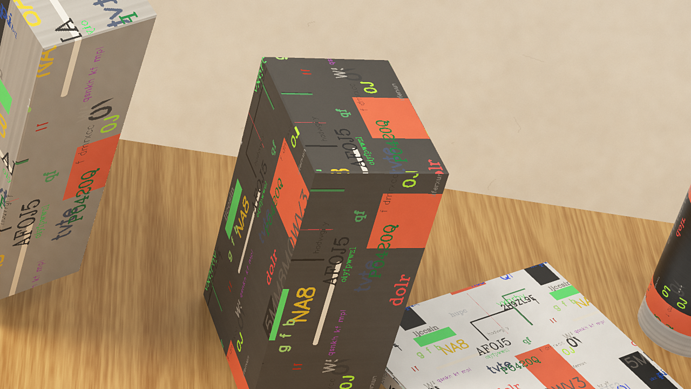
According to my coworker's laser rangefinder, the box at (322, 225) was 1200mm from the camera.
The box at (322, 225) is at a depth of 1200mm.
